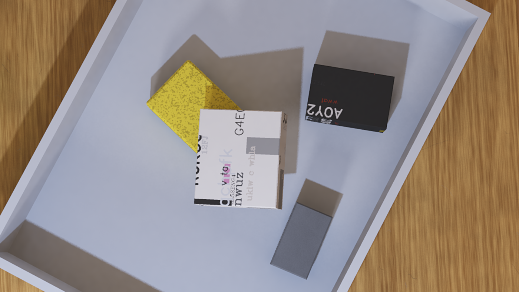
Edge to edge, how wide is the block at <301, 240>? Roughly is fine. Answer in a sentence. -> My estimate is 4 centimeters.
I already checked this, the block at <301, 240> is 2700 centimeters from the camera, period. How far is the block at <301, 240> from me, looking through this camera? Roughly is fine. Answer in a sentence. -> About 115 centimeters, going by the photo. Is 2700 centimeters a typo?
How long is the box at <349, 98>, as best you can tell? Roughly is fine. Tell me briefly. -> 7 centimeters end to end.
